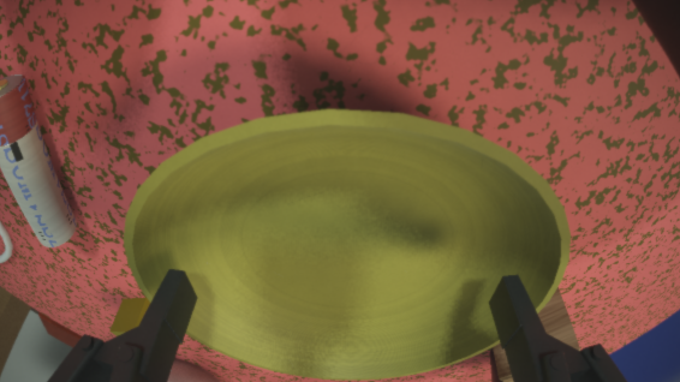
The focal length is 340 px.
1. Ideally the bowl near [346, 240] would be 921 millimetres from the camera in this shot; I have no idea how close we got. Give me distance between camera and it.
about 115 millimetres
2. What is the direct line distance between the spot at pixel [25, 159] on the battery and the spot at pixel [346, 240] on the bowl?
about 119 millimetres
